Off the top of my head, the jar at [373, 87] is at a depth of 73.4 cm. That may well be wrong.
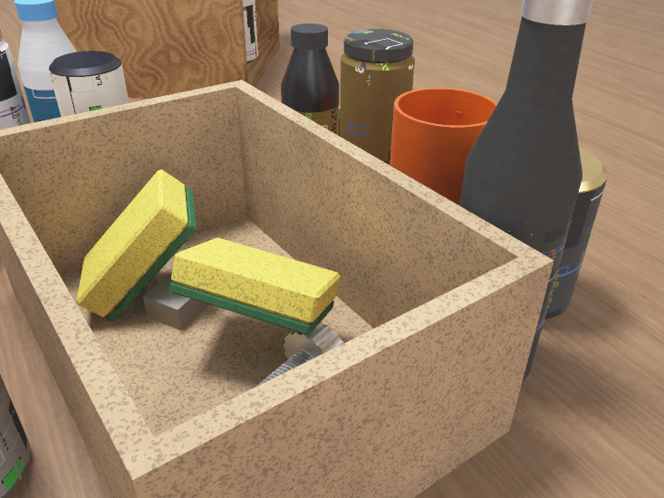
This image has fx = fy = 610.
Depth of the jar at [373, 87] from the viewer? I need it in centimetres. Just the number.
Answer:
57.8
